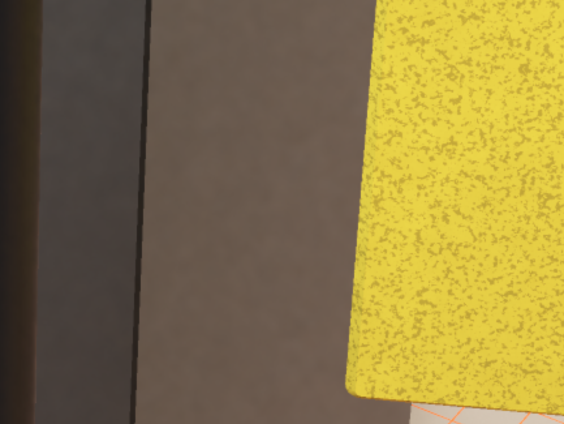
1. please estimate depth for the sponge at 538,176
64.7 cm
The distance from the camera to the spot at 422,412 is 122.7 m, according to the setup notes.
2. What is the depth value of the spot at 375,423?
112.7 cm
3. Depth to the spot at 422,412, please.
About 122.7 cm, going by the photo. Is 122.7 m a typo?
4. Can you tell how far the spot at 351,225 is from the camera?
103.5 cm
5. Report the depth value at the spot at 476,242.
65.6 cm
